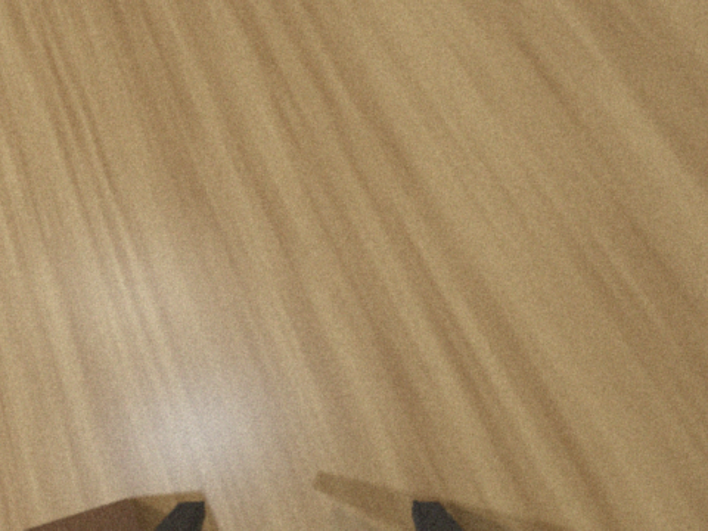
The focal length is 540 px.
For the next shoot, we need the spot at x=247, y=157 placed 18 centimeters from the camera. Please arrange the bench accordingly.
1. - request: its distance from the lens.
19.1 centimeters
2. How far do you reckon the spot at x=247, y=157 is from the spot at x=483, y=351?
10.4 centimeters
